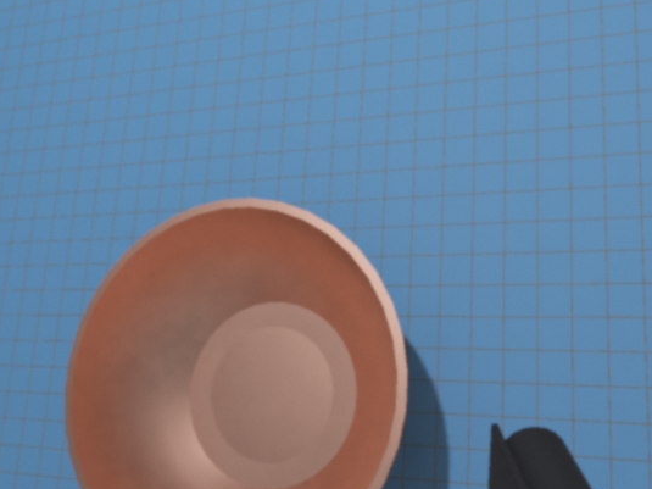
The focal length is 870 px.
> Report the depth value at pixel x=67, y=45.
about 396 millimeters
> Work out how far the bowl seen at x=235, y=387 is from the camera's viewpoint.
about 318 millimeters
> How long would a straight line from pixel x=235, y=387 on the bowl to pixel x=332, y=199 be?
about 78 millimeters
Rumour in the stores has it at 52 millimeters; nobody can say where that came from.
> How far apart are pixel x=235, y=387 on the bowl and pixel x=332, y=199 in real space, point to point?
about 78 millimeters
